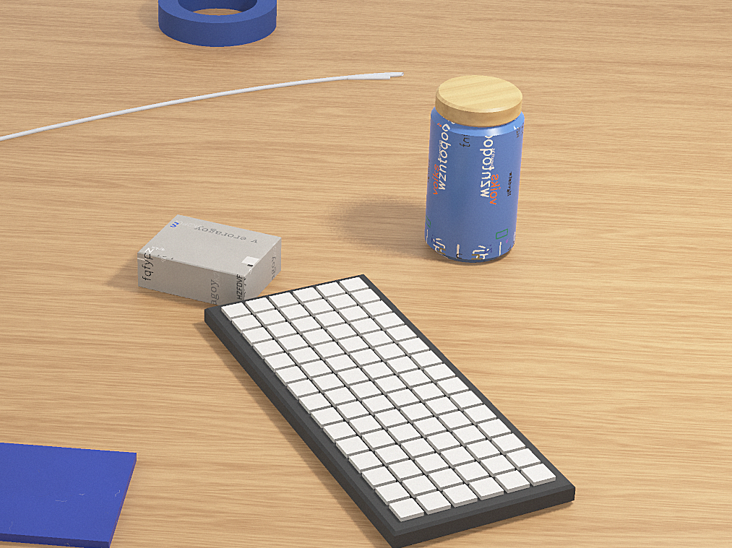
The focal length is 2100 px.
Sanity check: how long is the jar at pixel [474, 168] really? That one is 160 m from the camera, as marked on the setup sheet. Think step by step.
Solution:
160 m can't be right, so I'll go by the picture.
Depth ~ 160.0 cm
Edge pixels: (467, 261), (480, 75)
Size in the image = sqrt((480 - 467)**2 + (261 - 75)**2) = 186 px
True size = depth * size in the image / focal length = 160.0 * 186 / 2100 = 14.2 cm
